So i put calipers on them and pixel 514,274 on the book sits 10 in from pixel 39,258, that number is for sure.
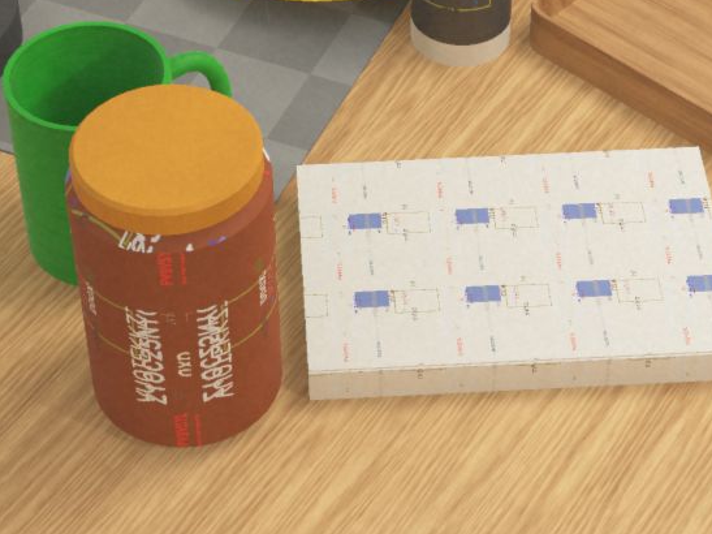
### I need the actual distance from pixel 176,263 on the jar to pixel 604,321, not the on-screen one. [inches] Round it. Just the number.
10

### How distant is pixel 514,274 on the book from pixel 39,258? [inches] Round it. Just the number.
10

